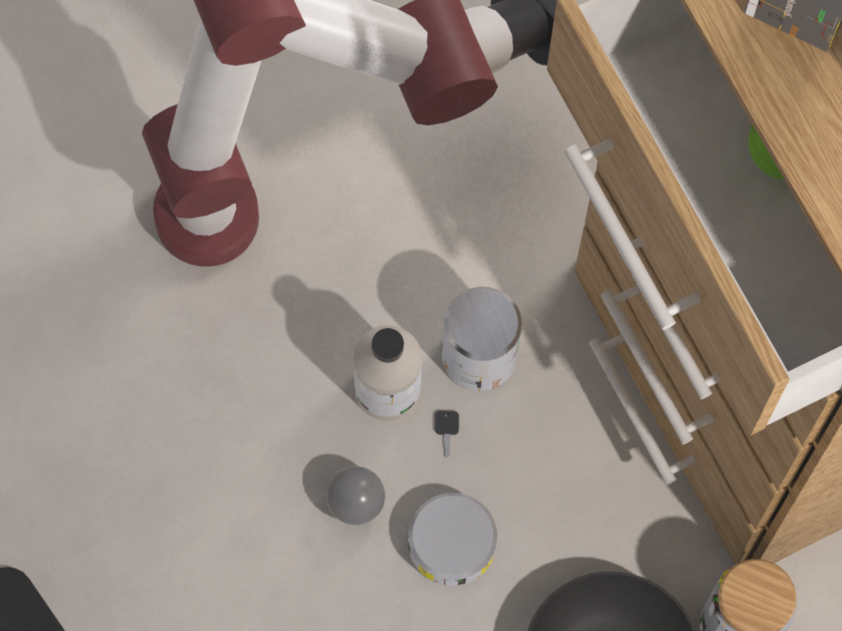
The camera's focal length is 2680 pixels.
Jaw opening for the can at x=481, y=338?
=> 7 cm.
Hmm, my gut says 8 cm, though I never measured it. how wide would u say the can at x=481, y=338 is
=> 7 cm.
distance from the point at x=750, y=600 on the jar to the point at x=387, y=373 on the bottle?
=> 40 cm.
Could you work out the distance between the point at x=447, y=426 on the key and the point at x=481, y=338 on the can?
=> 12 cm.
